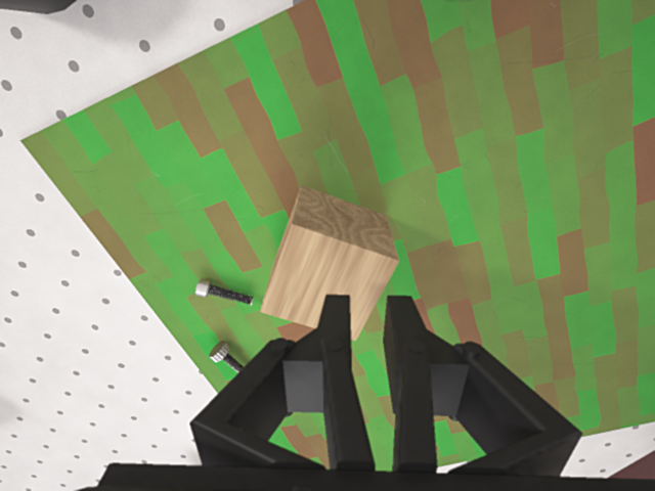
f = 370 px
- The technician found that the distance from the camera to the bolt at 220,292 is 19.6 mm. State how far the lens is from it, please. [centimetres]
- It looks closer to 19.6 cm, so I'd double-check that 19.6 mm.
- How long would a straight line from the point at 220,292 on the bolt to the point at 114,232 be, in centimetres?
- 6.1 cm
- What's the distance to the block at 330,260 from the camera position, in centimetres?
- 14.2 cm
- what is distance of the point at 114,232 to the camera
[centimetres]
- 18.7 cm
